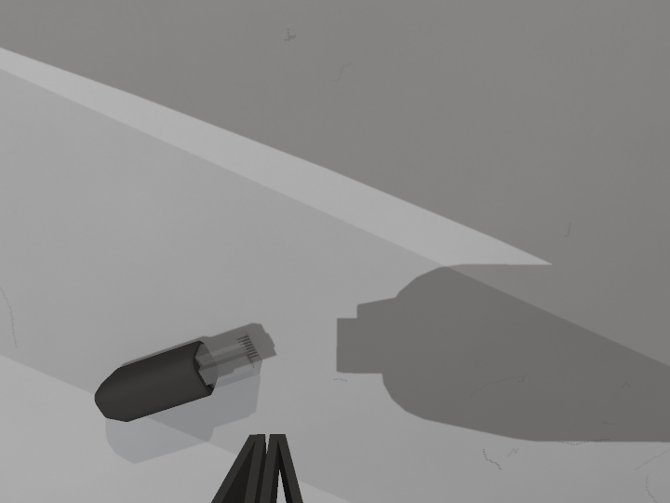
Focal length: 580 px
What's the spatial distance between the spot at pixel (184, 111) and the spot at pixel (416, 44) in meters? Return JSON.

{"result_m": 0.059}

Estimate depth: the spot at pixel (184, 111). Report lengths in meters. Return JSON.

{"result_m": 0.144}

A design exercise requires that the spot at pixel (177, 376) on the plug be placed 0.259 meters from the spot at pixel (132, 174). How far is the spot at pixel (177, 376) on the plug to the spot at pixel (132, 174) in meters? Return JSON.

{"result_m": 0.056}

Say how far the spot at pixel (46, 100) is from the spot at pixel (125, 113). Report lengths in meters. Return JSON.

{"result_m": 0.02}

